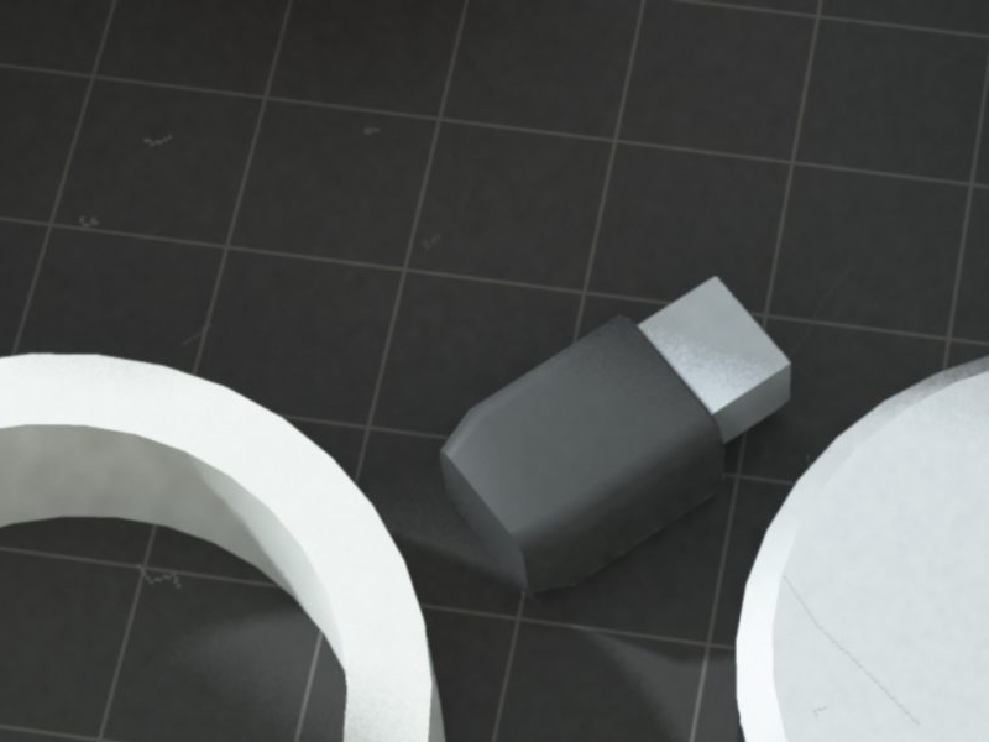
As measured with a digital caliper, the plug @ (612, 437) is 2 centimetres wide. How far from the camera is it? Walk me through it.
True size = 2.0 cm (as stated)
Edge pixels: (566, 349), (677, 517)
Size in pixels = √((677 − 566)² + (517 − 349)²) = 201 px
Focal length ≈ 3470 px
Distance from the camera = focal length × true size / size in pixels = 3470 × 2.0 / 201 = 34.5 cm
